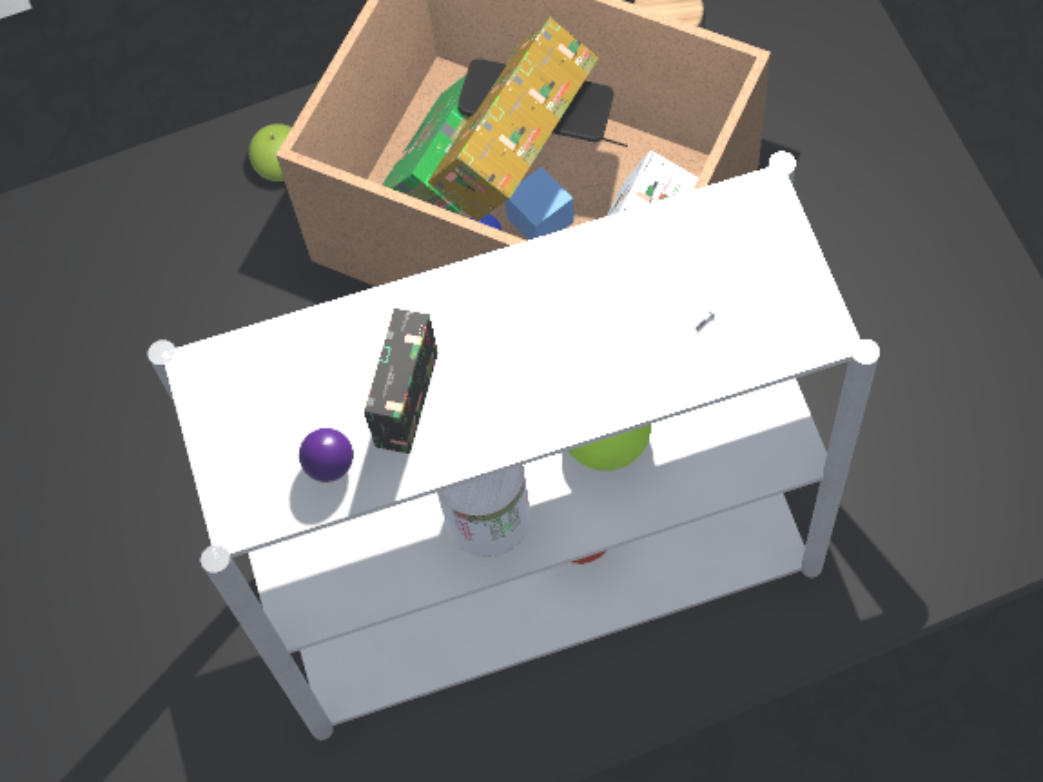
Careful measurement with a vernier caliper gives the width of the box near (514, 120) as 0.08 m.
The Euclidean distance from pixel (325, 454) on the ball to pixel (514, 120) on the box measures 0.66 m.
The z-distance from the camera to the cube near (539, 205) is 2.24 m.
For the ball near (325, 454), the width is 0.04 m.
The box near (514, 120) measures 0.08 m across.
